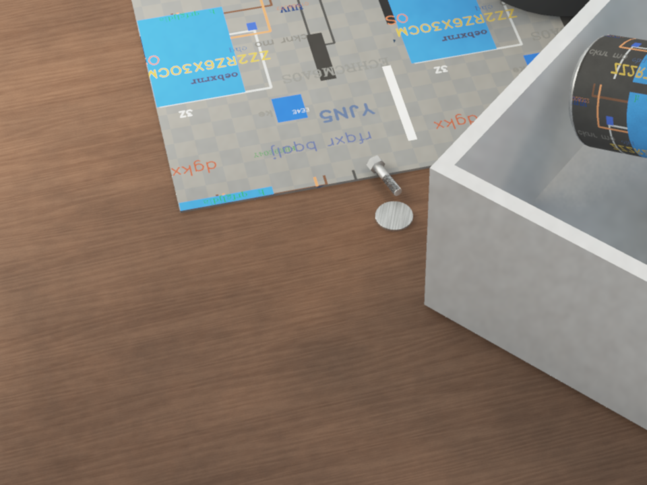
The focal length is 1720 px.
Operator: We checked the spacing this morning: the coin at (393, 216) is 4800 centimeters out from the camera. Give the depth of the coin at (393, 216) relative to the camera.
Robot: It looks closer to 107.2 centimeters, so I'd double-check that 4800 centimeters.
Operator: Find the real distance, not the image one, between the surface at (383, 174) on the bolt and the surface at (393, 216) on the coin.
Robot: Approximately 3 centimeters
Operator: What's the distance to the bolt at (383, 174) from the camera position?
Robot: Approximately 108.5 centimeters
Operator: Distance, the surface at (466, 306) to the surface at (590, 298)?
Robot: Approximately 10 centimeters
